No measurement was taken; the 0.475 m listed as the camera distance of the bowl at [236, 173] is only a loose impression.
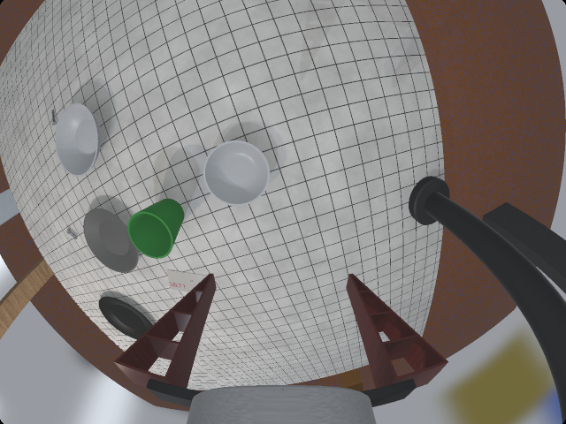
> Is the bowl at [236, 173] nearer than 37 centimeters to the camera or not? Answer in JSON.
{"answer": true}
